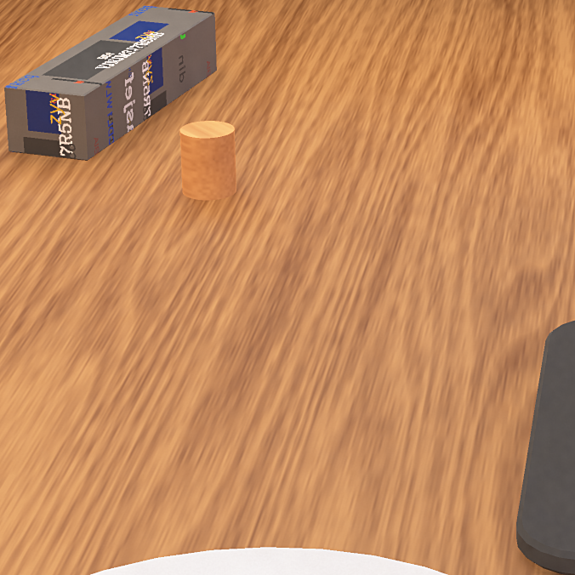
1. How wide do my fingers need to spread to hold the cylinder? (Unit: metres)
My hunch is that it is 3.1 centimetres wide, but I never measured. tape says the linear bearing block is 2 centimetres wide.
0.028
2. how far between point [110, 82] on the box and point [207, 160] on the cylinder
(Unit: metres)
0.114
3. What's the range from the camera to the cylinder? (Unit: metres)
1.163
